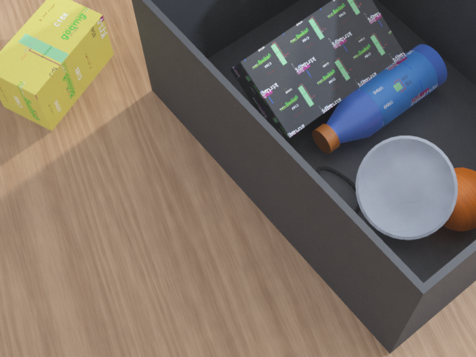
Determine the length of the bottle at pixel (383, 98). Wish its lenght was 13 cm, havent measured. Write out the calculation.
Distance from the camera ≈ 81.3 cm
Opposite edges: (318, 145), (440, 56)
Size in pixels = √((440 − 318)² + (145 − 56)²) = 151 px
Focal length ≈ 750 px
Physical size = distance from the camera × size in pixels / focal length = 81.3 × 151 / 750 = 16.4 cm
